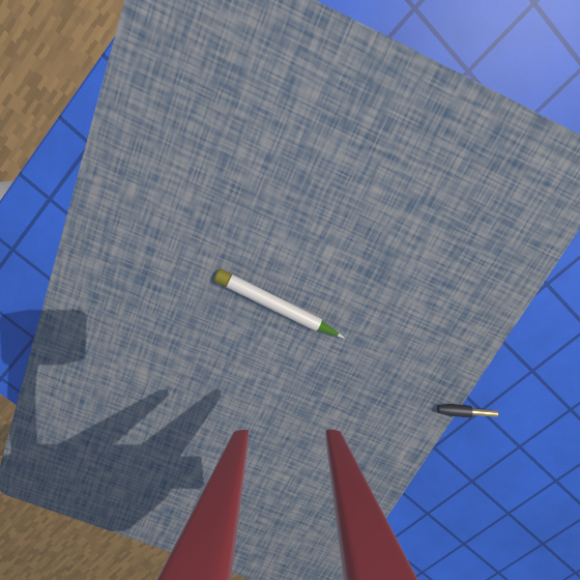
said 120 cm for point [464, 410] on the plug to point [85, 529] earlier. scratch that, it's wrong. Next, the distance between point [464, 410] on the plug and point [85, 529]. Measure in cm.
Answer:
146.4 cm or so.
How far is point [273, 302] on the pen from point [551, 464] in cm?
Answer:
That's roughly 22.7 cm.
